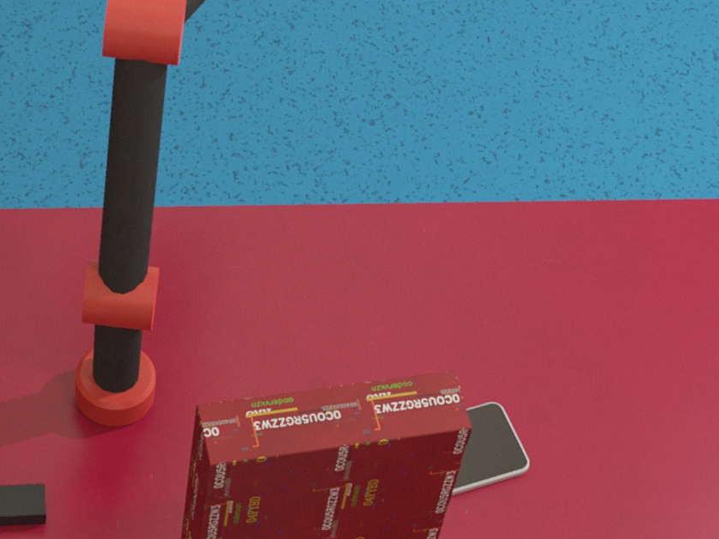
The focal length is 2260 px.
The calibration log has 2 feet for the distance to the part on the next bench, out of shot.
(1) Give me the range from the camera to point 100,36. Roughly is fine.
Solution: 10 feet
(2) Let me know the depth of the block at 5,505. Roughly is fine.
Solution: 6 feet
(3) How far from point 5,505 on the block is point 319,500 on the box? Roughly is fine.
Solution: 1 foot
